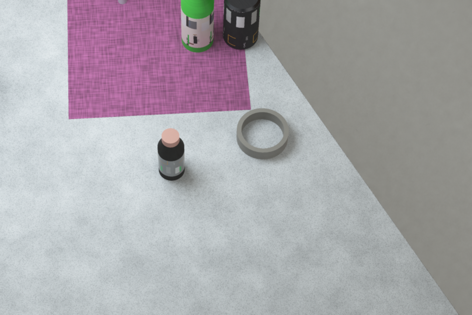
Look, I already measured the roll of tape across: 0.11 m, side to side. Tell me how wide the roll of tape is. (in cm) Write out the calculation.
Actual size: about 11.0 cm (your figure)
Answer: 11.0 cm
